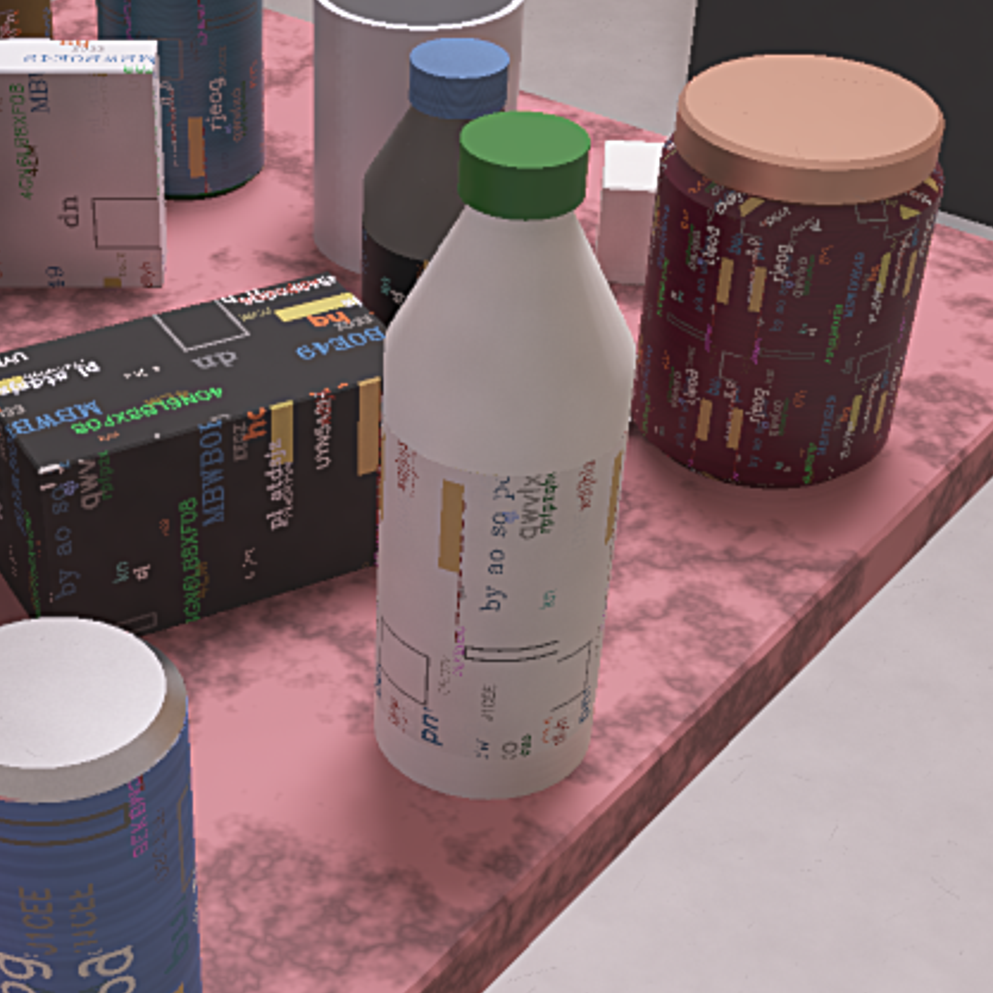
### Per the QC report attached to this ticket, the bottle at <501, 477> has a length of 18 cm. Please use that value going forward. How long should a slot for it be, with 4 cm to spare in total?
22 cm

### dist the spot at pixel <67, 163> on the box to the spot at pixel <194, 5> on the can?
8.6 cm

